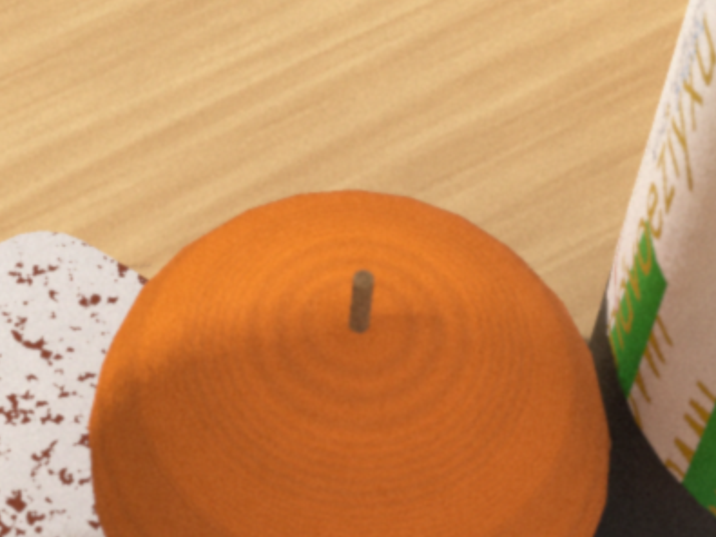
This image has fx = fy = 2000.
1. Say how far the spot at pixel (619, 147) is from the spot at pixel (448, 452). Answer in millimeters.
My estimate is 112 mm.
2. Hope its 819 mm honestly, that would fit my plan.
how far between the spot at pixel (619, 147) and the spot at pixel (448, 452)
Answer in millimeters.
112 mm or so.
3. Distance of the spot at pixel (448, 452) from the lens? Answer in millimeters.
Close to 234 mm.
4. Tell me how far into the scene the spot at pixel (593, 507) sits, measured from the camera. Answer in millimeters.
It's 252 mm away.
